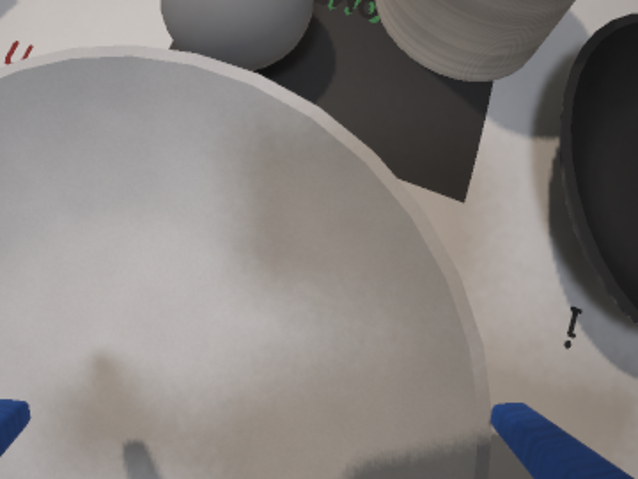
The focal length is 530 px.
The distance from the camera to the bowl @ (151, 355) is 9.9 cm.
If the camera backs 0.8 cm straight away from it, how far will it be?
10.7 cm
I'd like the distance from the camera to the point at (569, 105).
9.3 cm
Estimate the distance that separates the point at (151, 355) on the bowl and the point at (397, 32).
8.7 cm
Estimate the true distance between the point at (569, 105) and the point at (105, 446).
11.2 cm
